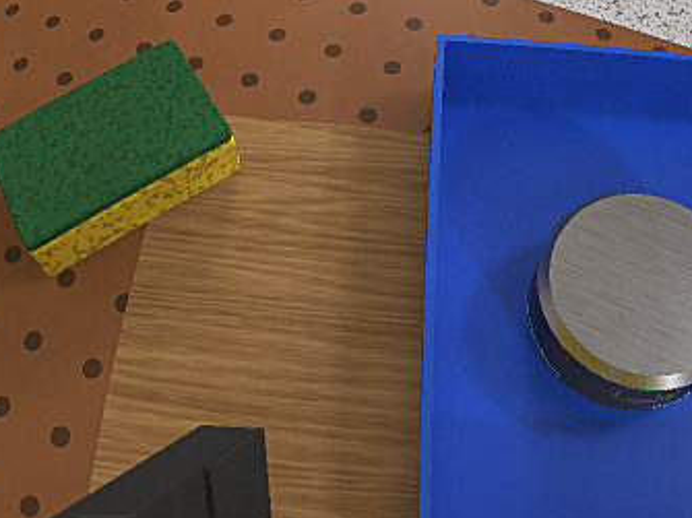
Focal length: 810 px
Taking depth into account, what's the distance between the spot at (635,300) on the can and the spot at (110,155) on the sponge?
Close to 221 mm.
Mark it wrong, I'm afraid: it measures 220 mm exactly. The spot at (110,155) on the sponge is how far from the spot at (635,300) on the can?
It comes to 220 mm.
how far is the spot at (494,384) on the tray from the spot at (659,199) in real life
I get 99 mm.
